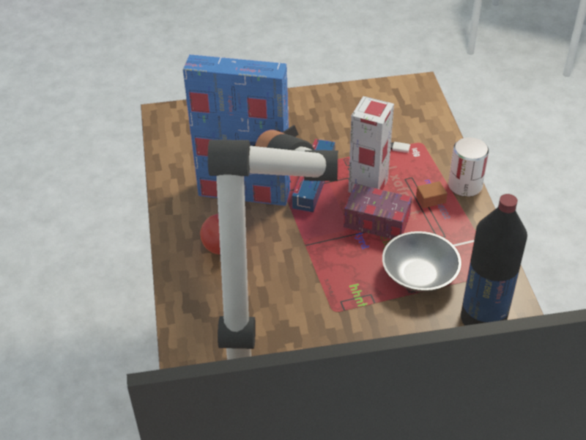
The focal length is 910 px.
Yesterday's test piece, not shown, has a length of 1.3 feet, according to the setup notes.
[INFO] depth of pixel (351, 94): 7.3 feet
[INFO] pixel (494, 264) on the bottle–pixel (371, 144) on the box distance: 1.4 feet
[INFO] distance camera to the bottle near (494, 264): 5.1 feet
